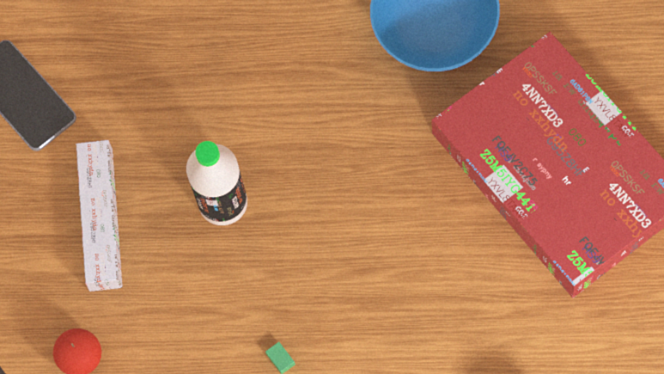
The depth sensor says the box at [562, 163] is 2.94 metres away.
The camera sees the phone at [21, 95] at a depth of 3.05 metres.
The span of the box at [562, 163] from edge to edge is 0.21 metres.
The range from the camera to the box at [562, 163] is 2.94 metres.
